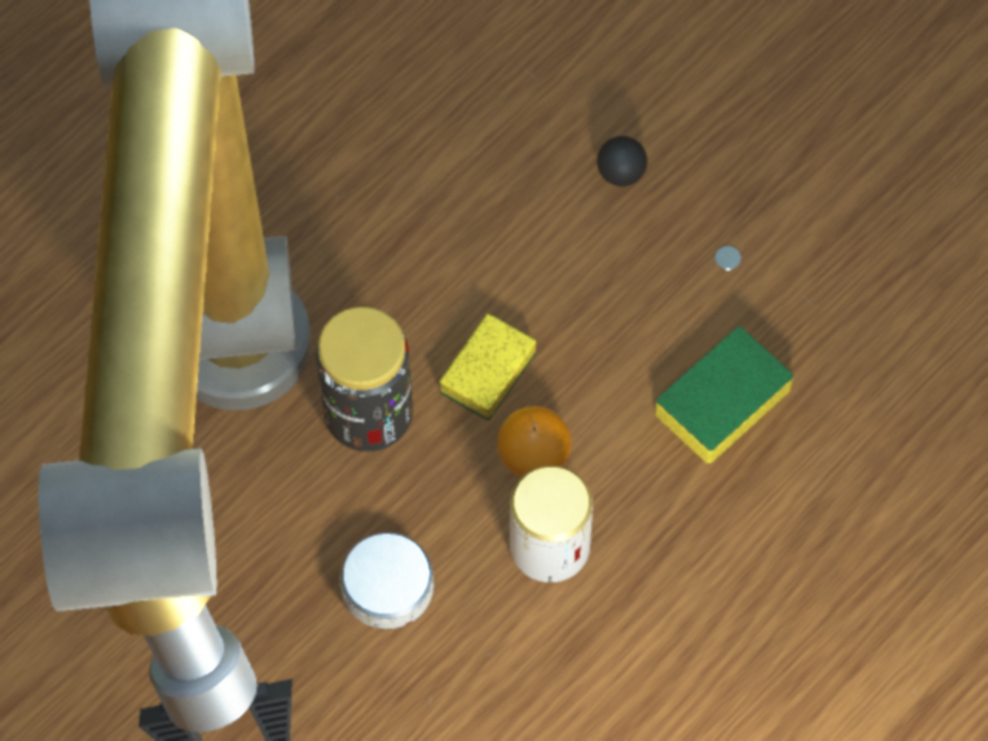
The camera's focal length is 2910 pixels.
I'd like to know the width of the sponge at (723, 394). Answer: ~0.08 m.
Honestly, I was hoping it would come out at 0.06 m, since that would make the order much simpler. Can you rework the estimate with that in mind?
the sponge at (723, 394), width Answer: ~0.08 m.
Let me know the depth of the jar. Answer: ~2.61 m.
